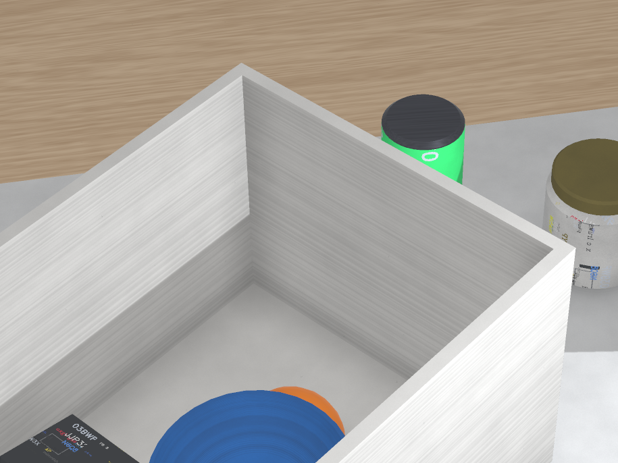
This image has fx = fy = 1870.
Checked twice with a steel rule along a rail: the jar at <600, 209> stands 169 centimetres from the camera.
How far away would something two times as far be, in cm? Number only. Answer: 338
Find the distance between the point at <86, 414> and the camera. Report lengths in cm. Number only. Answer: 166
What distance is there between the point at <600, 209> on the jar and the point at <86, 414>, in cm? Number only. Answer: 49
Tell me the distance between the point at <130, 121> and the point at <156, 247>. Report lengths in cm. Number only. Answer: 191
